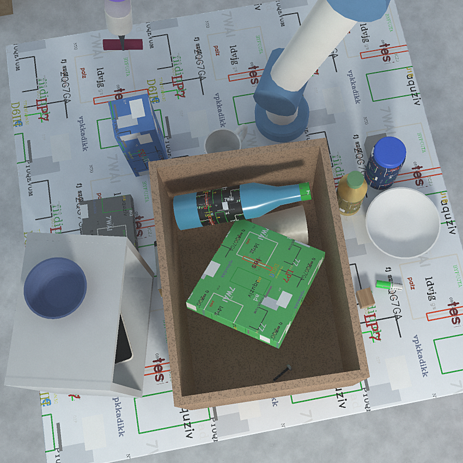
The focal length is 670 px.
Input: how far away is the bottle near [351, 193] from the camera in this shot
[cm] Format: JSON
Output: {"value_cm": 121.1}
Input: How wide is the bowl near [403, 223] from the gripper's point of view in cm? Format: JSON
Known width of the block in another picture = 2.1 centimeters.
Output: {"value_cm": 14.3}
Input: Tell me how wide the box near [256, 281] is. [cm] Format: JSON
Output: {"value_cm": 16.9}
